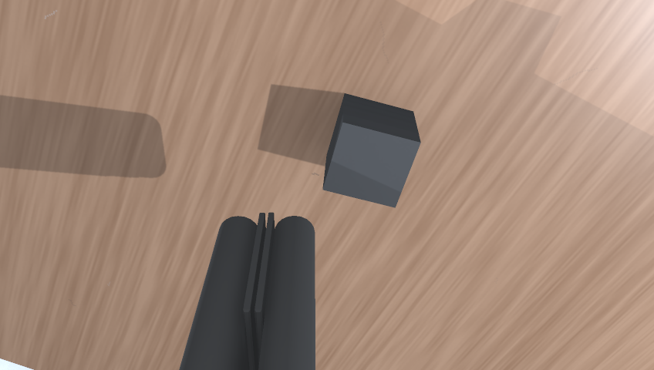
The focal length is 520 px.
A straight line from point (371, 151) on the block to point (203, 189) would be 5.8 cm long.
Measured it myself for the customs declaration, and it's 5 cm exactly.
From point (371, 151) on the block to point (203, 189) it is 5 cm.
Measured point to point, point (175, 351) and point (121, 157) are 7 cm apart.
